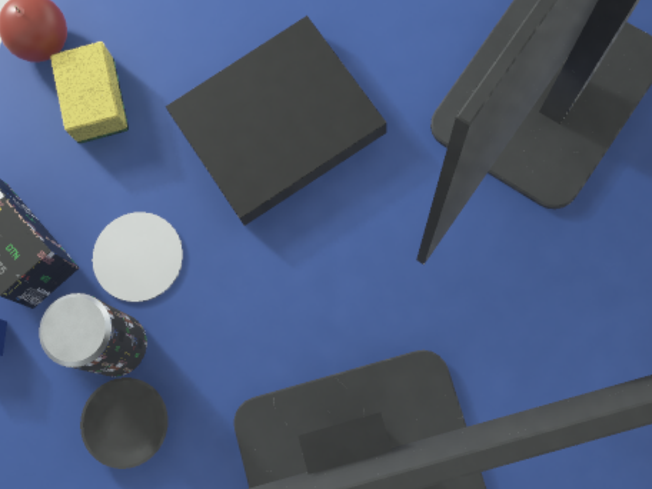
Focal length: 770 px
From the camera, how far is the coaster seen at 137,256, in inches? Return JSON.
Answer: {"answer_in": 31.9}
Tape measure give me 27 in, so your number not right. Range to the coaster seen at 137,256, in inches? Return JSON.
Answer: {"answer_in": 27}
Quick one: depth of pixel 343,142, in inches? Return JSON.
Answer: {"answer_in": 26.7}
